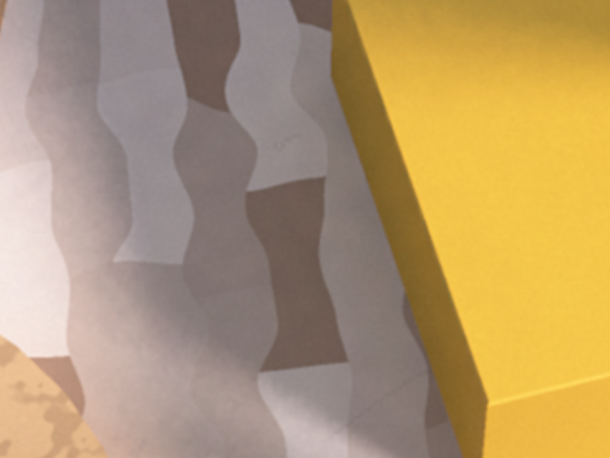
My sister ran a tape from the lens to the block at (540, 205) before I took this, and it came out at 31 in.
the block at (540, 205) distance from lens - 31 in
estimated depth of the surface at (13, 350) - 31.6 in
